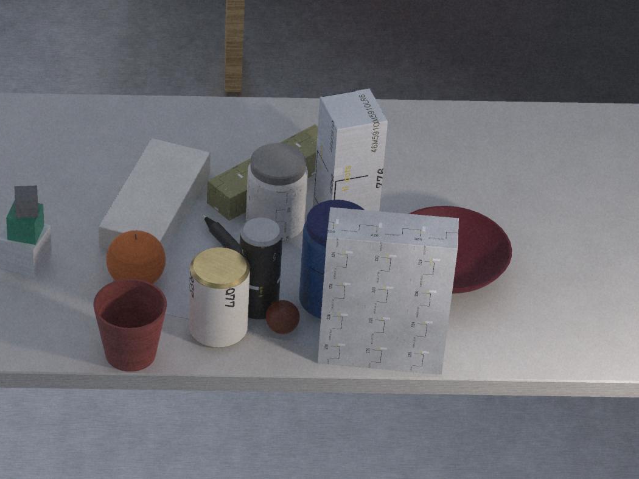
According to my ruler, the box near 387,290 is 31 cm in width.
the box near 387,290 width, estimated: 31 cm.
